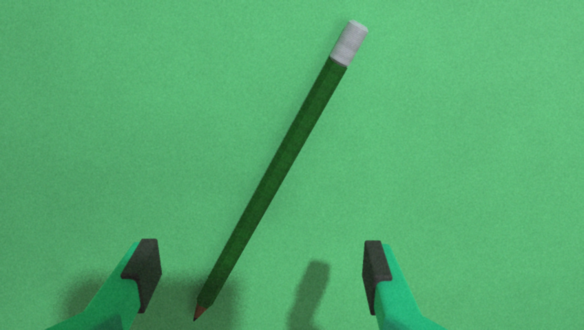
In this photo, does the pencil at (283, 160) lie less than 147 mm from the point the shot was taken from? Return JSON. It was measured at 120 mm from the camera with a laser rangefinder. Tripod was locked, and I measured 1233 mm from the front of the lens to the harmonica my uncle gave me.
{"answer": true}
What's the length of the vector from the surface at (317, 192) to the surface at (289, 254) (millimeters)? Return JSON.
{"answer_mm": 24}
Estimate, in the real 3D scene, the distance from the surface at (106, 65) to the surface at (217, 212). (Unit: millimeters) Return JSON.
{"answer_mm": 52}
